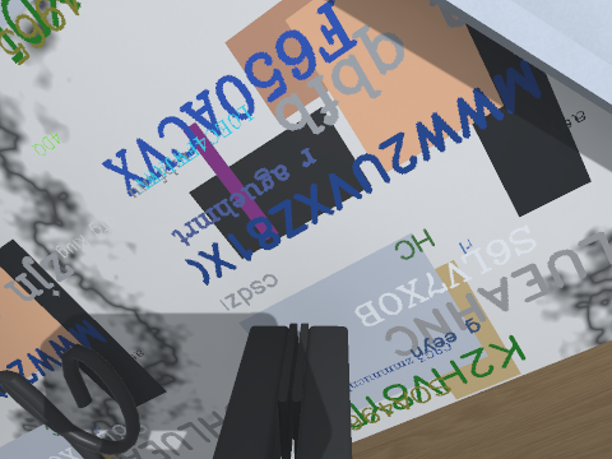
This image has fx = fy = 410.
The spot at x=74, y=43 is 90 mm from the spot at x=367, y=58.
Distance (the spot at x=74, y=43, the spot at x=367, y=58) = 90 mm
